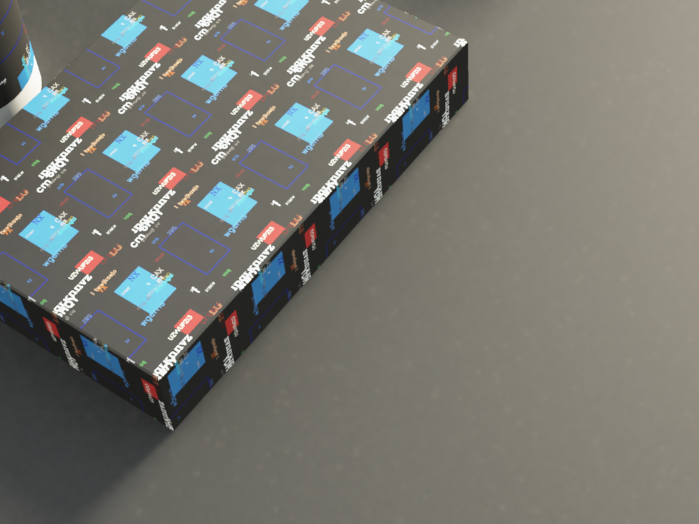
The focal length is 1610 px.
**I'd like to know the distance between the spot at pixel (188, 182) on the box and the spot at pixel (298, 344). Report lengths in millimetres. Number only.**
78

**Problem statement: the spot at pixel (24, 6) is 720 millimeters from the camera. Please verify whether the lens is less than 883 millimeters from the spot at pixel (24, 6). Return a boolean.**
True

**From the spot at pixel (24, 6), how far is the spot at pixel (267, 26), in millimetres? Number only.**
133

